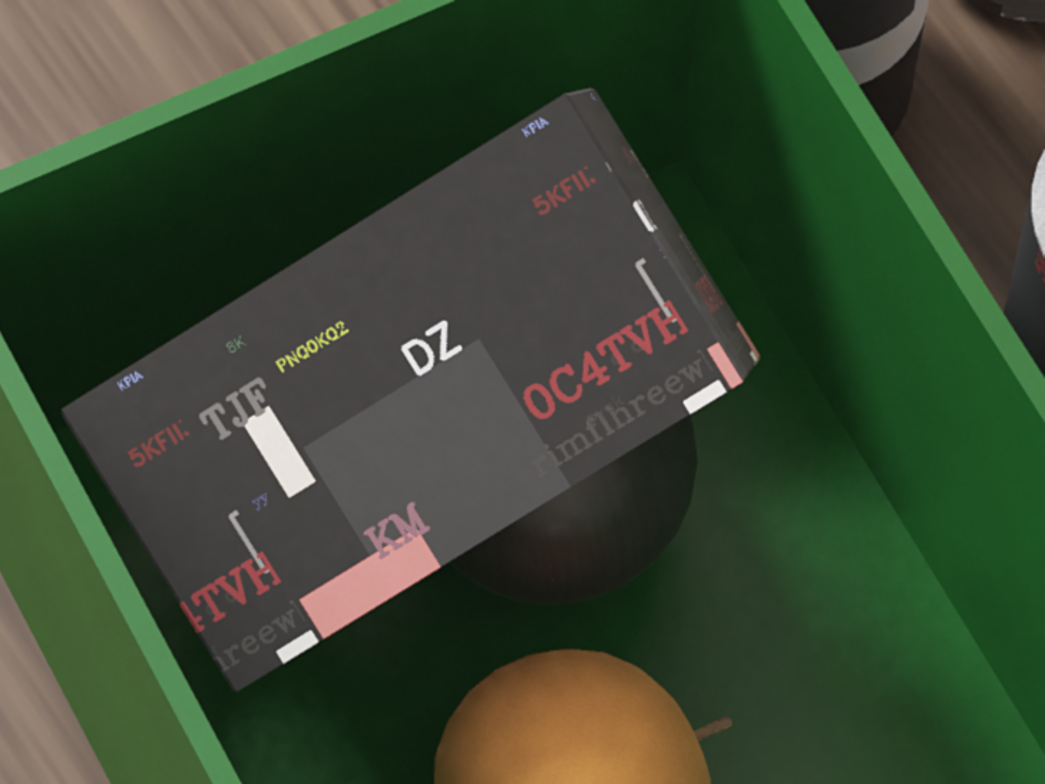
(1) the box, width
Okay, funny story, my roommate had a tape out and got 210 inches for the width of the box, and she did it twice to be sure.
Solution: About 2.8 inches, going by the photo. Is 210 inches a typo?
